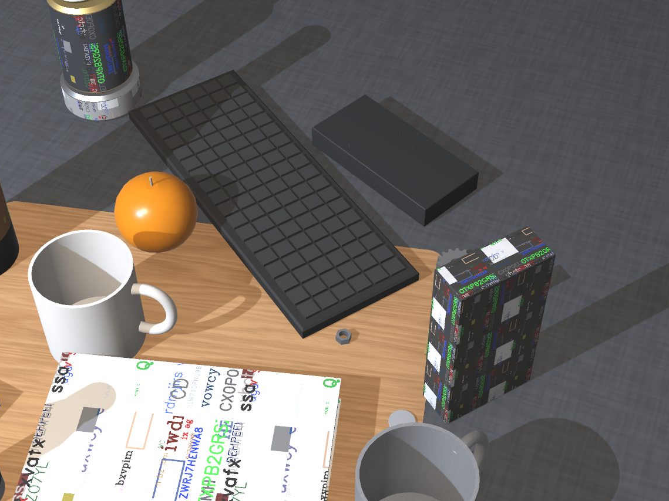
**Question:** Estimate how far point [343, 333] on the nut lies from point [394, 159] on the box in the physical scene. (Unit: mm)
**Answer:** About 214 mm.

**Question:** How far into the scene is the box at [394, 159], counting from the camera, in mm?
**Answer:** About 1188 mm.

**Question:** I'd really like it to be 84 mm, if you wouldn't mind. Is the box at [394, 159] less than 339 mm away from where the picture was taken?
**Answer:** No.

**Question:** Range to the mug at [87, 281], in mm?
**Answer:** About 1077 mm.

